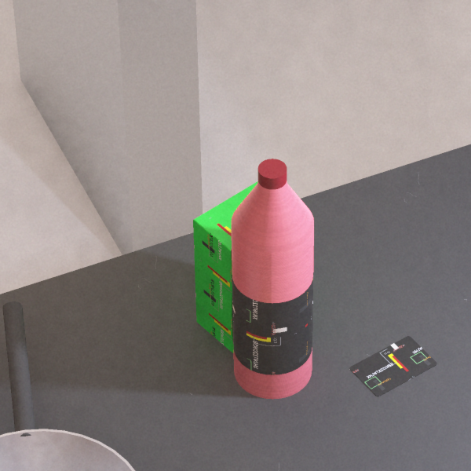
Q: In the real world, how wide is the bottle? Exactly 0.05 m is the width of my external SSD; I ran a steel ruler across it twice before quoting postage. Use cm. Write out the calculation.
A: Depth: about 254.9 cm
Endpoints: (232, 278), (312, 278)
Size in the image = 312 - 232 = 80 px
Focal length: about 2380 px
True size = depth * size in the image / focal length = 254.9 * 80 / 2380 = 8.6 cm
